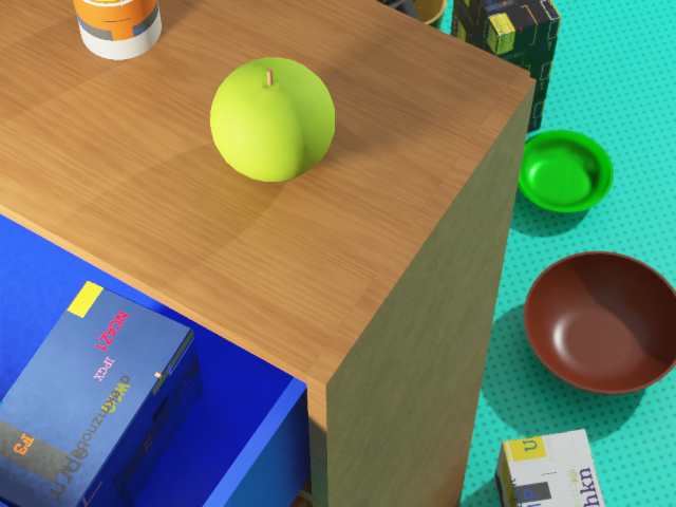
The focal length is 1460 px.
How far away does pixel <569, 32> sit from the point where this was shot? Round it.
152 centimetres, roughly.
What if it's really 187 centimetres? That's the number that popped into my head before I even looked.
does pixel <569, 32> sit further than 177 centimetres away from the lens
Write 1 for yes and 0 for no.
0
